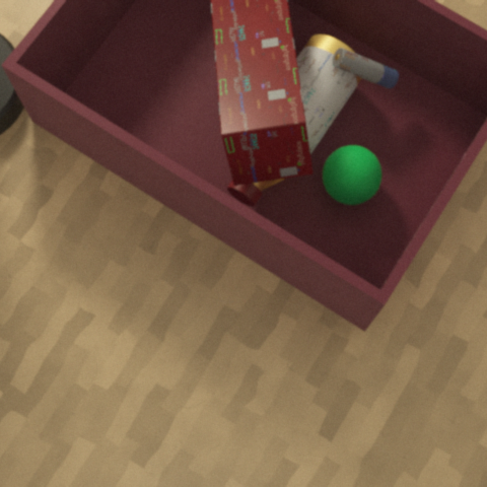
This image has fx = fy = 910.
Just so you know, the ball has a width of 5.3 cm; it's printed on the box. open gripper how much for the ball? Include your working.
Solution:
Actual size = 5.3 cm (given)
So the width is 5.3 cm.
